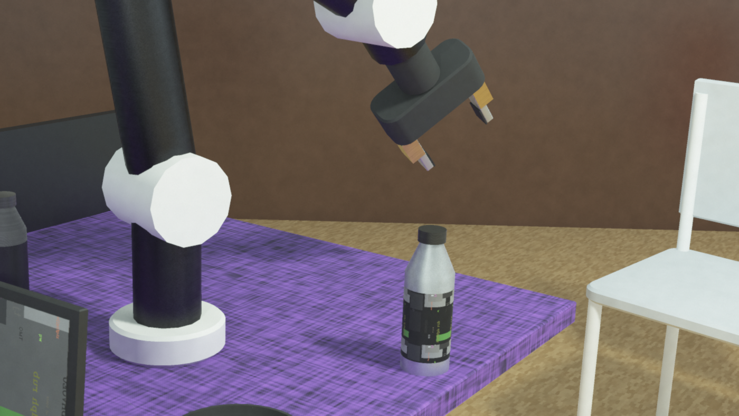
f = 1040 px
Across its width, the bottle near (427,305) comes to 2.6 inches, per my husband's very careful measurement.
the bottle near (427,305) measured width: 2.6 inches
